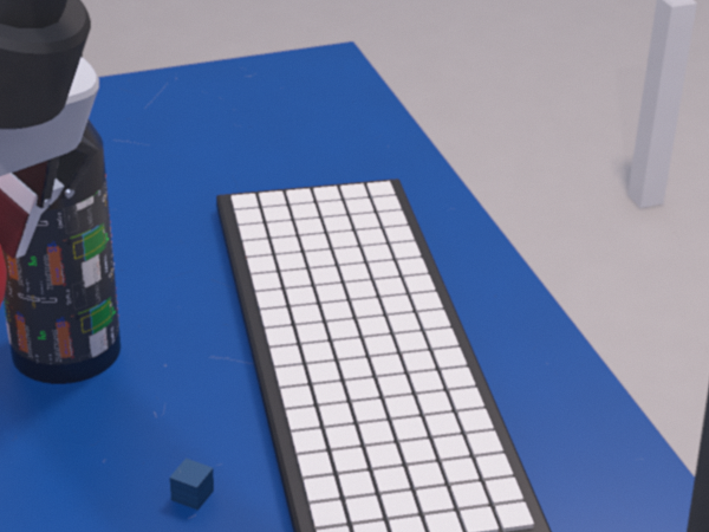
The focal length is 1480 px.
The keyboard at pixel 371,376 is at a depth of 86.2cm.
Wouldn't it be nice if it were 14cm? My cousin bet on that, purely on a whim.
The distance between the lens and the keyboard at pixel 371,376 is 86.2cm.
